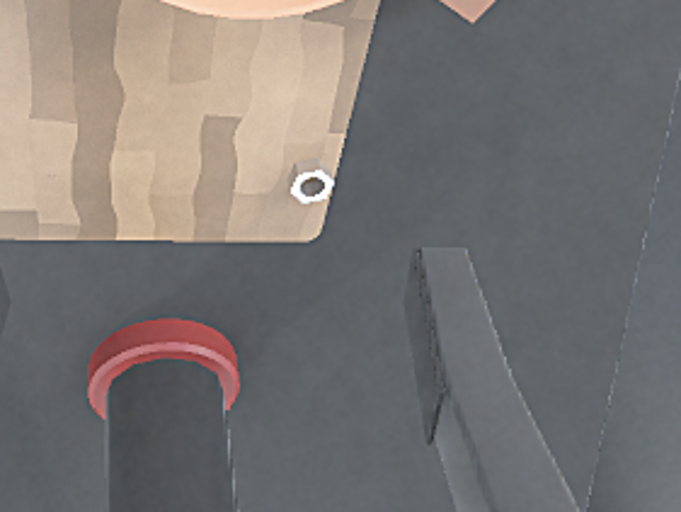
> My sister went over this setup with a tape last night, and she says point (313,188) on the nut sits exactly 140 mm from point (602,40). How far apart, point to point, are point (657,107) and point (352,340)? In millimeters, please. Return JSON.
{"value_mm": 199}
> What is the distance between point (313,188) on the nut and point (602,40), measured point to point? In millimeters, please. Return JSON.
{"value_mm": 140}
